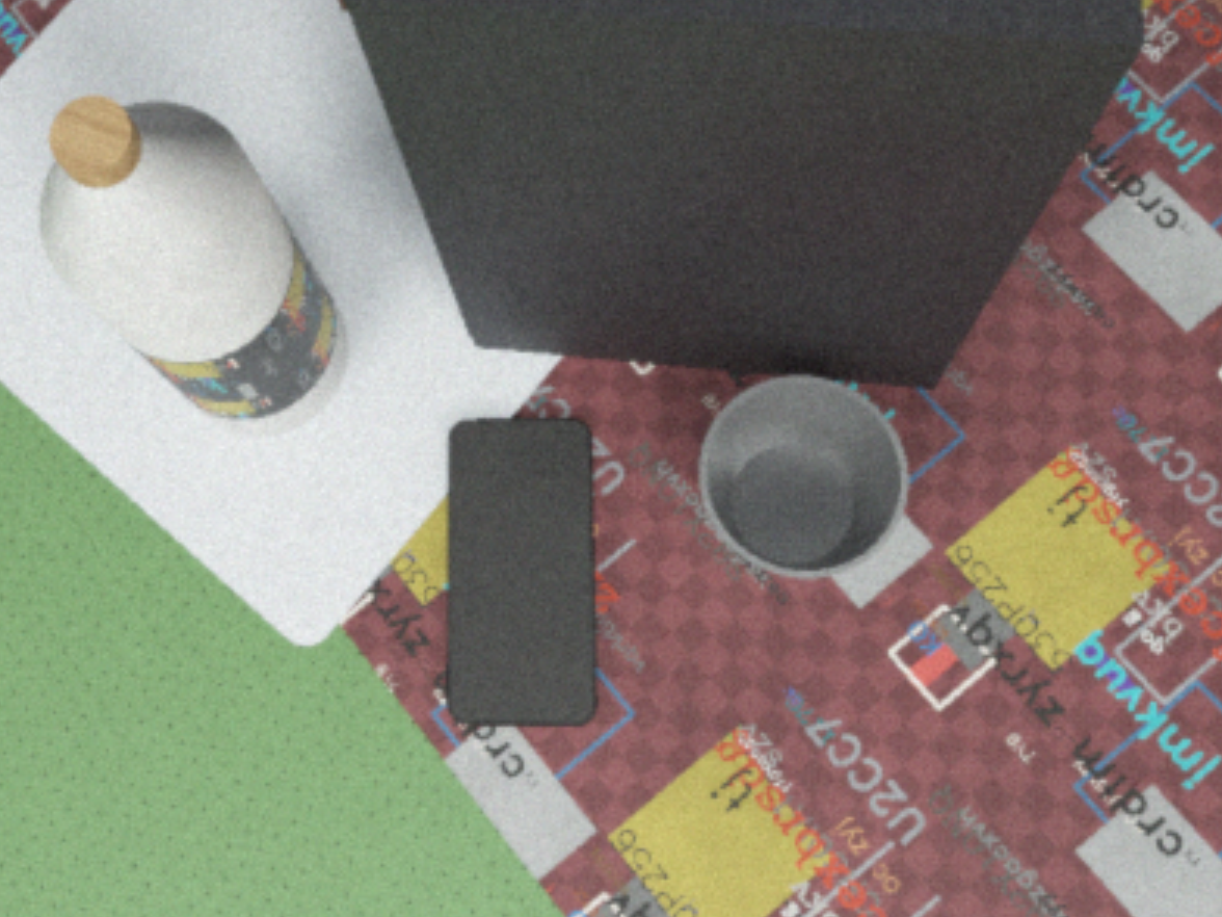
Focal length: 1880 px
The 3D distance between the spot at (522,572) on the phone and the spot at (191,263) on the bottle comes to 275 mm.
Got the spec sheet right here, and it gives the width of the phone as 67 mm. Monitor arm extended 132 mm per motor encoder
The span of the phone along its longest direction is 139 mm.
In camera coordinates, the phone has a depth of 862 mm.
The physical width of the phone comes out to 67 mm.
